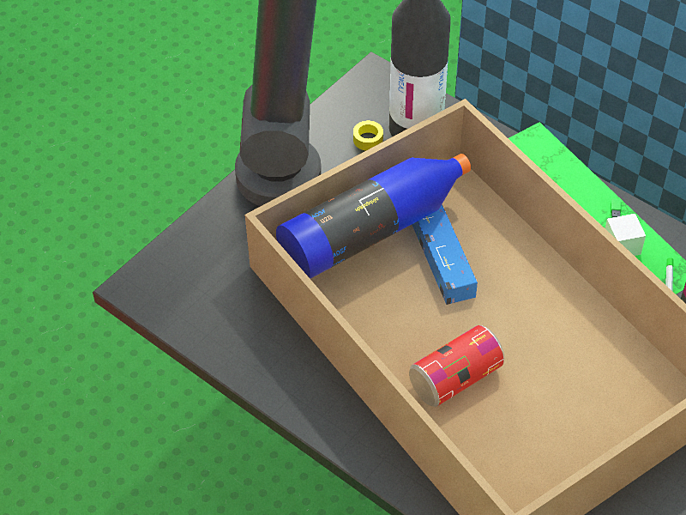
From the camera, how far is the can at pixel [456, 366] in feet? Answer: 6.1
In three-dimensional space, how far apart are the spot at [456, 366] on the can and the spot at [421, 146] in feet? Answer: 1.3
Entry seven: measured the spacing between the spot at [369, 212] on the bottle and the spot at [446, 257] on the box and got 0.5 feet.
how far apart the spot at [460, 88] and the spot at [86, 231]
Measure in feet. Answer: 3.2
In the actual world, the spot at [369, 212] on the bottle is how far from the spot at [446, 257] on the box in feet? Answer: 0.5
